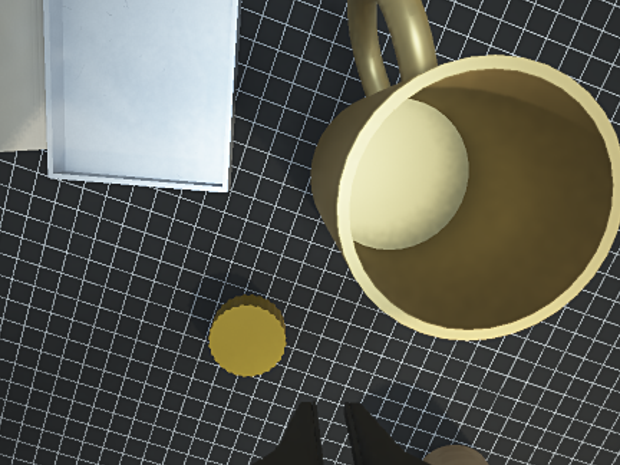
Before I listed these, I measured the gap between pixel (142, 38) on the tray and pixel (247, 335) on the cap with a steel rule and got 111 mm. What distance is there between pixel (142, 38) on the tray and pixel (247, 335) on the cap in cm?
It comes to 11.1 cm.
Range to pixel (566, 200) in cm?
11.7 cm.
